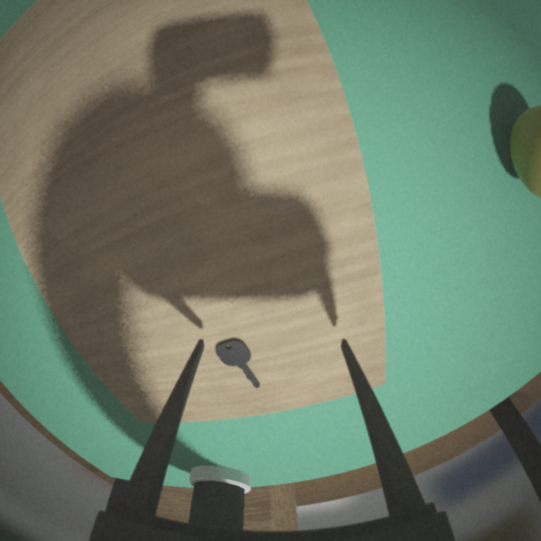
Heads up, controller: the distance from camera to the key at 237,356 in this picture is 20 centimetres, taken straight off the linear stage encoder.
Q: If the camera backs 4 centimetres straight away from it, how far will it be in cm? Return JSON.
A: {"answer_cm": 24}
